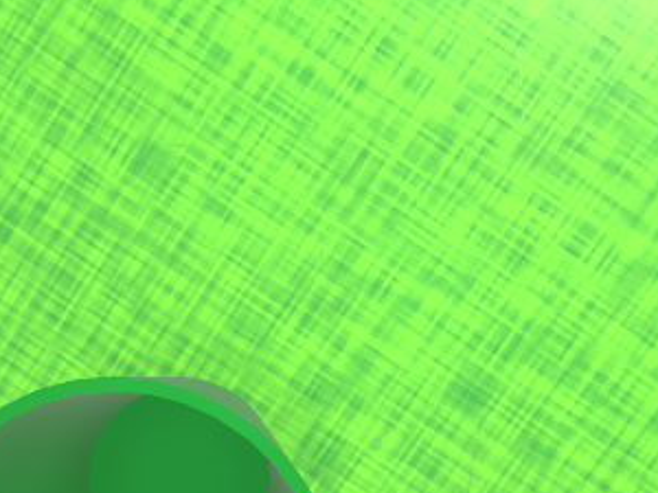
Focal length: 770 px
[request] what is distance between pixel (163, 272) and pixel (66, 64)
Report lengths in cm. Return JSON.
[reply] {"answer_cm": 7}
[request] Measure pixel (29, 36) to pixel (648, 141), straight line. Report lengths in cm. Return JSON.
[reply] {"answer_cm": 19}
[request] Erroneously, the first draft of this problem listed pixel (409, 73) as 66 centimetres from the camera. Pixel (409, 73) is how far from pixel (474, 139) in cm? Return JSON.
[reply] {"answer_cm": 3}
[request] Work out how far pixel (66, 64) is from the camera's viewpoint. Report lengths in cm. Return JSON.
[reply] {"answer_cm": 24}
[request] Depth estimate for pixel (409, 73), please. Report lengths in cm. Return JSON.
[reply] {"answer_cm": 24}
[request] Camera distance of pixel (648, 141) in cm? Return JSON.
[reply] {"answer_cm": 25}
